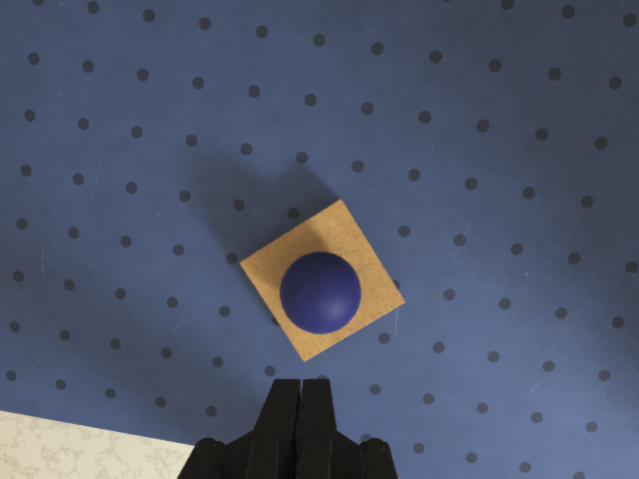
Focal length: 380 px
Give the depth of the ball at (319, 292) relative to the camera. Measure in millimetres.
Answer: About 274 mm from the camera.
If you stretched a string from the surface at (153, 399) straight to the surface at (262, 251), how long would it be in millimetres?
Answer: roughly 211 mm
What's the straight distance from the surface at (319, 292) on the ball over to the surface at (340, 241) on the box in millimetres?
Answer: My estimate is 74 mm.
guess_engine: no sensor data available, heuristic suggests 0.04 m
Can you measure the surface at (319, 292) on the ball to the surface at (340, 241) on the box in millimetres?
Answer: I get 74 mm.
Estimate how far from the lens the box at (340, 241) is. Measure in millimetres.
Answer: 336 mm.
